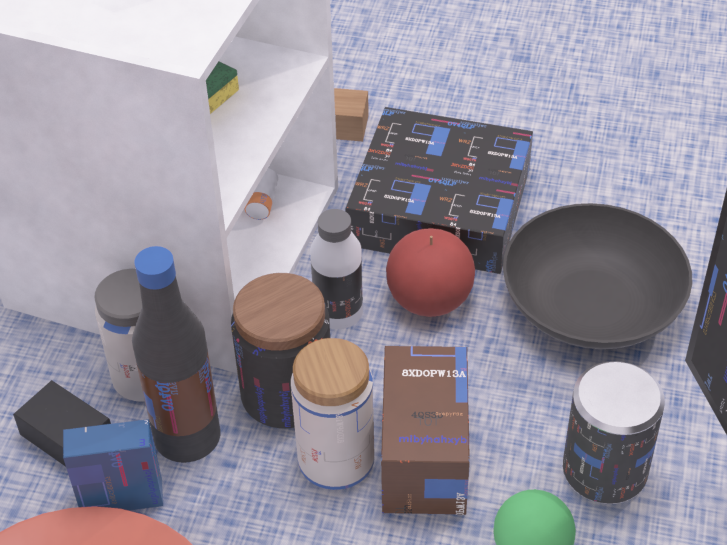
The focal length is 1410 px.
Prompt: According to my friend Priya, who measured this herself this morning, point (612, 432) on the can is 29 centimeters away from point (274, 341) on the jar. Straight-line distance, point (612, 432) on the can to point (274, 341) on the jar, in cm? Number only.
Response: 29

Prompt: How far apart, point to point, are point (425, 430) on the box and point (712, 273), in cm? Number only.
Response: 28

